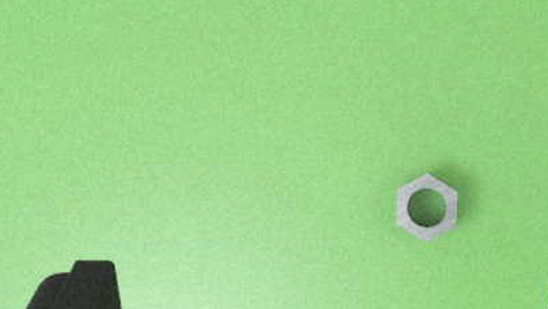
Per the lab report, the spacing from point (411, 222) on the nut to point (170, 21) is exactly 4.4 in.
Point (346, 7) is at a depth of 10.3 in.
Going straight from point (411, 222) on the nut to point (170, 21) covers 4.4 in.
